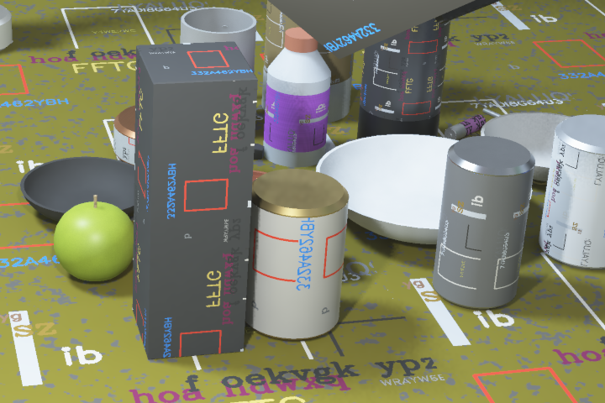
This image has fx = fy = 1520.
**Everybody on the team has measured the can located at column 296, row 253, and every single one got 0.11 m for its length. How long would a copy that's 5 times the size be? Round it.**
0.55 m

